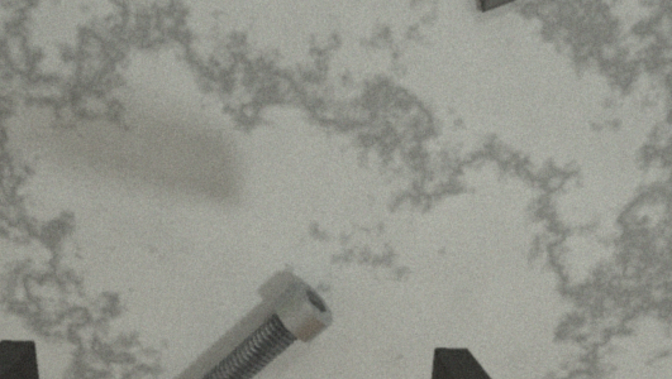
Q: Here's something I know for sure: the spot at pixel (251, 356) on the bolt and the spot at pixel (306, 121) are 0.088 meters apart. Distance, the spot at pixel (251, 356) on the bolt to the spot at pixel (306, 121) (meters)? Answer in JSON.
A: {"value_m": 0.088}
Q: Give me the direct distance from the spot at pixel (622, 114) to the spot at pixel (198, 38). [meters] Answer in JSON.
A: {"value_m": 0.146}
